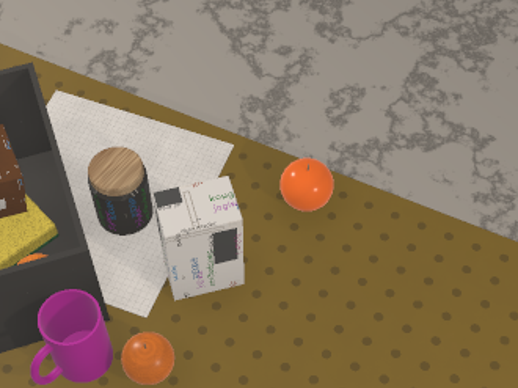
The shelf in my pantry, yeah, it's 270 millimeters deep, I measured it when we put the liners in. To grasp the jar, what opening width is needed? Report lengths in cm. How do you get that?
Distance ≈ 114.7 cm
Edges: (92, 196), (148, 185)
Span in the image = √((148 - 92)² + (196 - 185)²) = 57 px
Focal length ≈ 900 px
Real span = distance × span in the image / focal length = 114.7 × 57 / 900 = 7.3 cm
